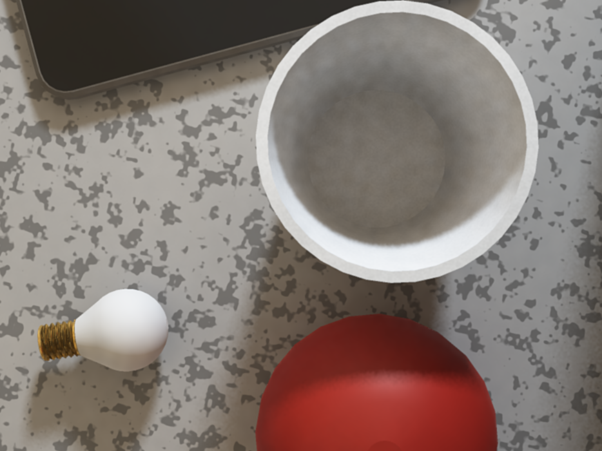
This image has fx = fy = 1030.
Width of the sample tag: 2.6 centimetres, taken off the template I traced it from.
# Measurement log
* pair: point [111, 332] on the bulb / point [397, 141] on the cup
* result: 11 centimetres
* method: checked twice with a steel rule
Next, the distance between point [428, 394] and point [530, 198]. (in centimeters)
It comes to 9.2 centimetres.

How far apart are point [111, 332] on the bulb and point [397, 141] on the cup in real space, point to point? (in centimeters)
Using the given value, 11 centimetres.

